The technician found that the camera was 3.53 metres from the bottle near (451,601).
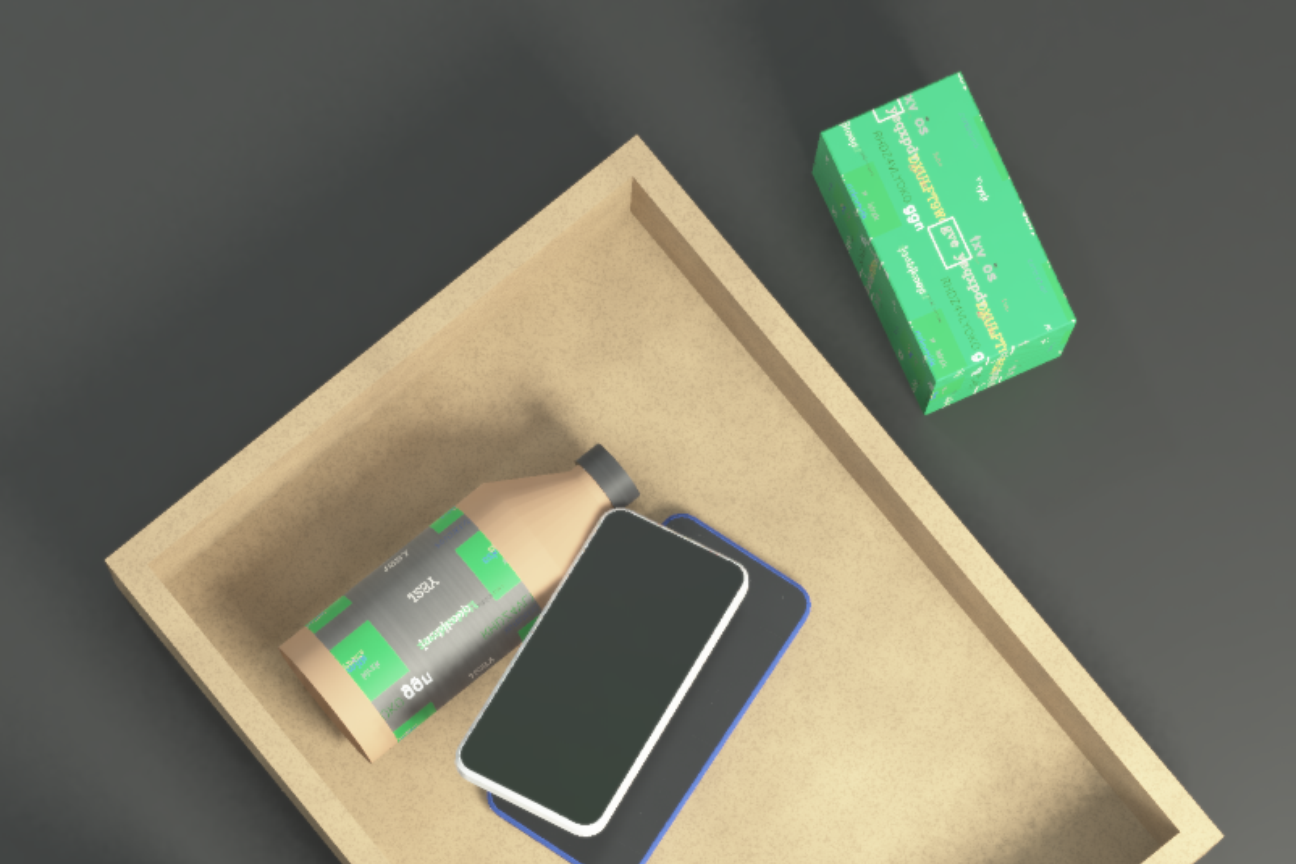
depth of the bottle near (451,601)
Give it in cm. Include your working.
Distance = 353.0 cm, as given
No estimate is needed, so the answer is 353.0 cm.
